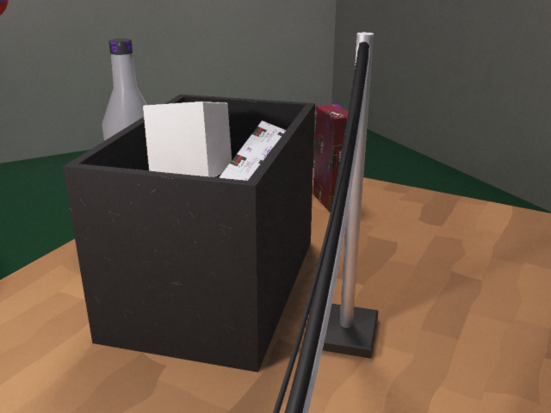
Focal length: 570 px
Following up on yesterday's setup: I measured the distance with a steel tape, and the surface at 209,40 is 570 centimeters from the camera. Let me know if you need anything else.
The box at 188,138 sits 88 centimeters from the camera.
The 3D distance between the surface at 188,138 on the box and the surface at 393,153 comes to 476.9 centimeters.
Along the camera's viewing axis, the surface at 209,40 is 570 centimeters out.
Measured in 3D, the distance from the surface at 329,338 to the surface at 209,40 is 519.3 centimeters.
